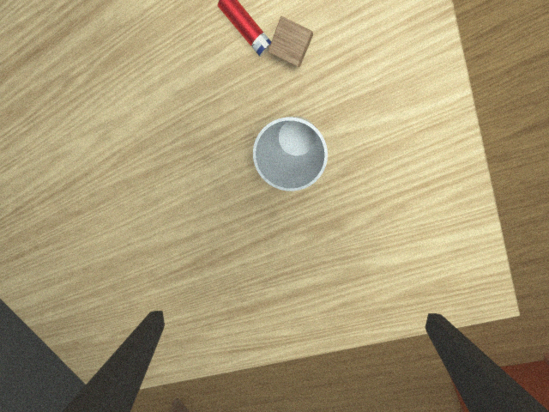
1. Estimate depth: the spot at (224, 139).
0.4 metres.
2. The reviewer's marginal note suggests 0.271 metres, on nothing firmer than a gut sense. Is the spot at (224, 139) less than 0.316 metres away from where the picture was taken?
No.
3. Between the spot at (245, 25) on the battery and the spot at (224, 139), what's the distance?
0.141 metres.
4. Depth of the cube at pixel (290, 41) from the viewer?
0.306 metres.
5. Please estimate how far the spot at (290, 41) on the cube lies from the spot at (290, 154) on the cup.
0.135 metres.
